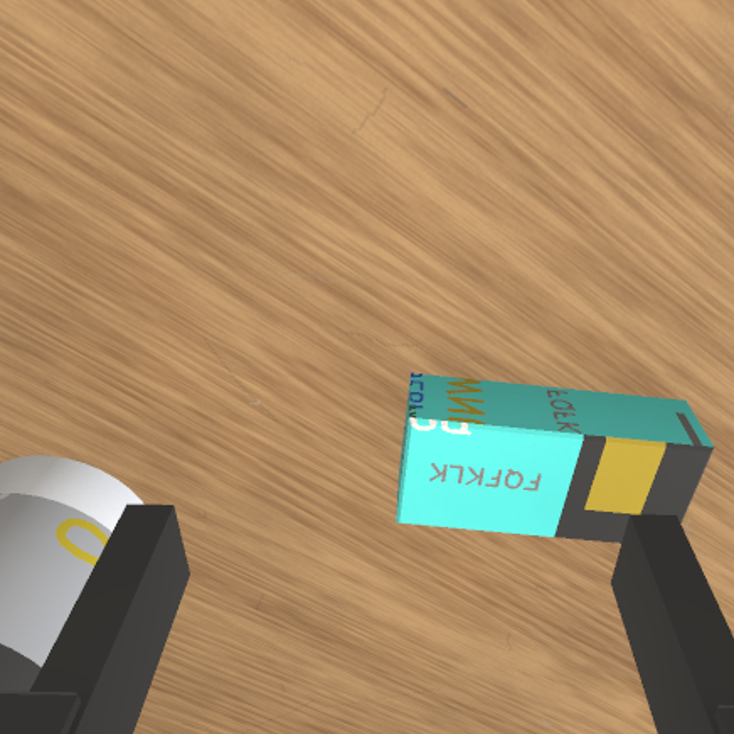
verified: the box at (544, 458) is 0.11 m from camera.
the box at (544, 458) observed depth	0.11 m
